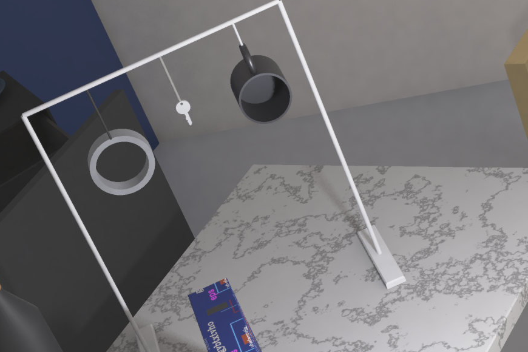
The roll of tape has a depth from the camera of 210 centimeters.
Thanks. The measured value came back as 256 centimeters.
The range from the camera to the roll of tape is 256 centimeters.
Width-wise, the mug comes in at 9 centimeters.
